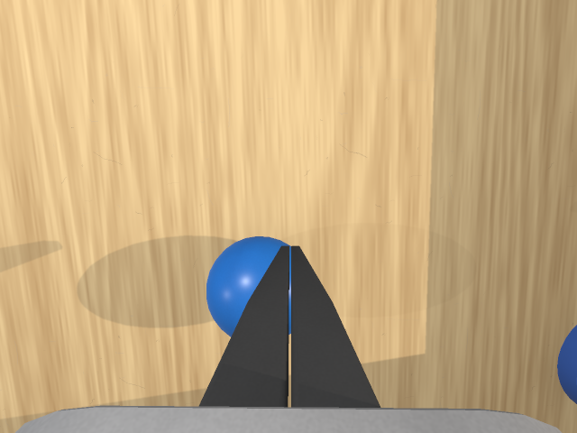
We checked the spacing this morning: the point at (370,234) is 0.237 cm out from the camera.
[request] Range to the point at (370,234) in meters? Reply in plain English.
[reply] It looks closer to 0.237 m, so I'd double-check that 0.237 cm.
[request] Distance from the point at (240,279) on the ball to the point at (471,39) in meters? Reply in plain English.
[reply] Close to 0.217 m.
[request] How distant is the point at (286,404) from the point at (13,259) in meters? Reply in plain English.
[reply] Roughly 0.262 m in a straight line.
